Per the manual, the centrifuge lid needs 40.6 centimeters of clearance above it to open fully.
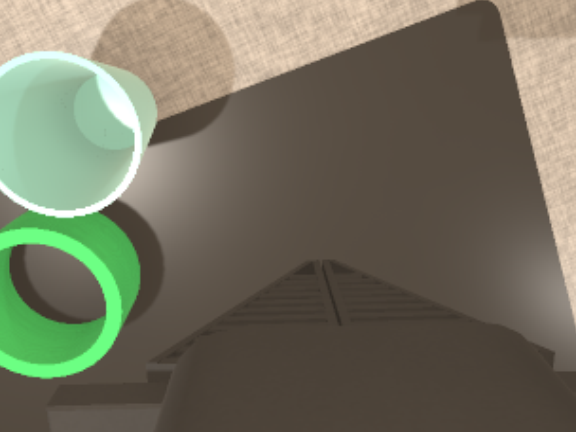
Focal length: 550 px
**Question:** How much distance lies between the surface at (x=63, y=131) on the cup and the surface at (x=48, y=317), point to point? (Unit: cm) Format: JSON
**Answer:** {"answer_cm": 13.4}

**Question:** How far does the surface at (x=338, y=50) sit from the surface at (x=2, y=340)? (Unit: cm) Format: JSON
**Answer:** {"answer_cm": 26.2}

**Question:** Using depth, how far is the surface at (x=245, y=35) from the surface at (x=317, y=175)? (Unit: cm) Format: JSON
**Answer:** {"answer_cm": 9.5}

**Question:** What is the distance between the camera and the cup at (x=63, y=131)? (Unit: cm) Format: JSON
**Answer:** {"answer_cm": 30.6}

